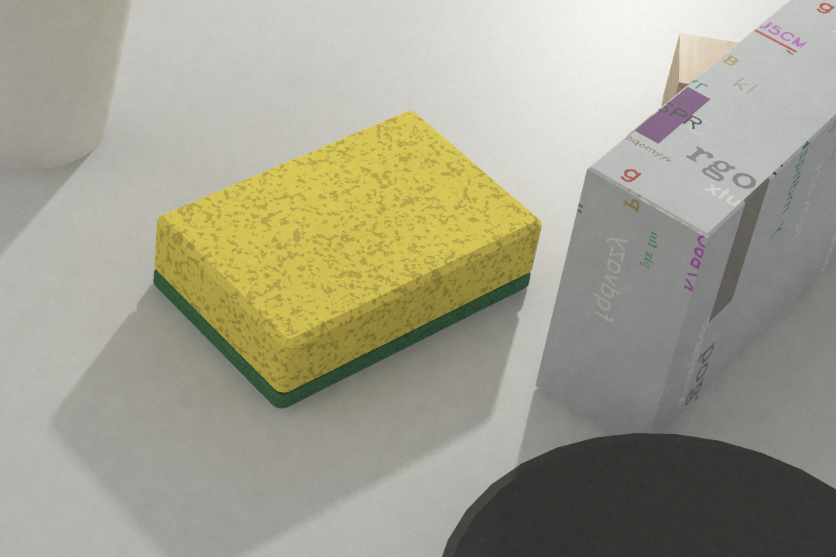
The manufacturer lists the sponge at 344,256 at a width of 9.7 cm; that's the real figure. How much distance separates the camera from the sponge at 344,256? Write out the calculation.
True span = 9.7 cm (from the question)
Opposite edges: (299, 156), (397, 351)
Span in the image = sqrt((397 - 299)^2 + (351 - 156)^2) = 218 px
Focal length: about 2190 px
Distance = focal length * true span / span in the image = 2190 * 9.7 / 218 = 97.4 cm
